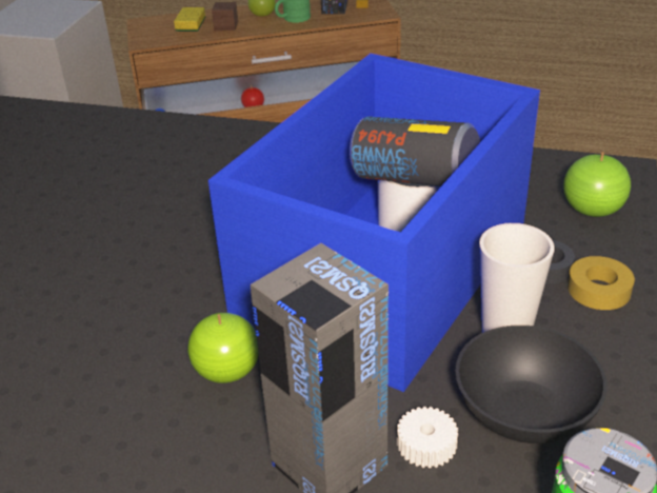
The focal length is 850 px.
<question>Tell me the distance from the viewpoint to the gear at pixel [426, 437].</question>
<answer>Roughly 0.713 m.</answer>
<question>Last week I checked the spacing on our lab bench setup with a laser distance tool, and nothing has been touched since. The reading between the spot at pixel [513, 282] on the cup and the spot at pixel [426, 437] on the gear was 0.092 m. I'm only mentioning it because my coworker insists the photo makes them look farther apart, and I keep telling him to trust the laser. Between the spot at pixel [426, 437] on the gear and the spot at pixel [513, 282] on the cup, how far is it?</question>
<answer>0.092 m.</answer>
